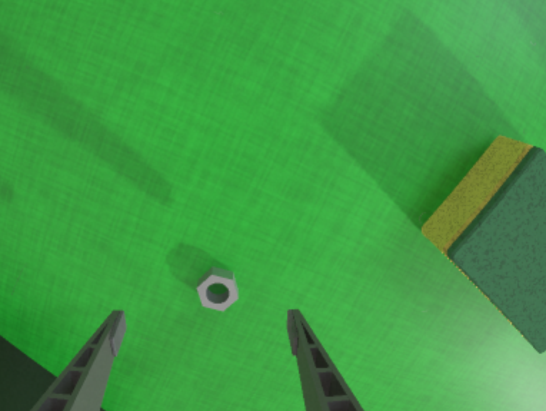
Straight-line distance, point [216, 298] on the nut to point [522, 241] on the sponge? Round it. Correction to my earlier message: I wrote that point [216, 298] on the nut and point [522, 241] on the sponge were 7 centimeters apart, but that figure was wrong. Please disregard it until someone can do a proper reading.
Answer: 13 centimeters
